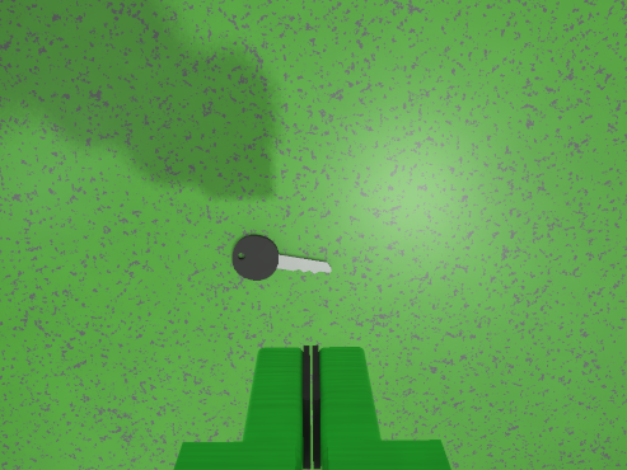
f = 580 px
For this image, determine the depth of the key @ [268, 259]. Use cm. 31.3cm
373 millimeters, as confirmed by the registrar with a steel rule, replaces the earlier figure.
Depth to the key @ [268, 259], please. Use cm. 37.3cm
